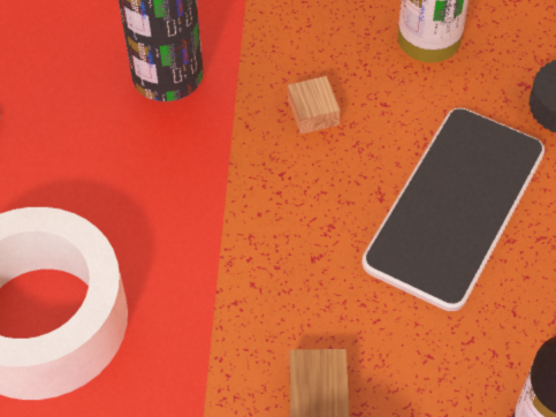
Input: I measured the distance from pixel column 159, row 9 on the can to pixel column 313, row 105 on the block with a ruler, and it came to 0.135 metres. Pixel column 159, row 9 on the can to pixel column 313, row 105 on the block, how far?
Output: No need to estimate: it's 0.135 metres.
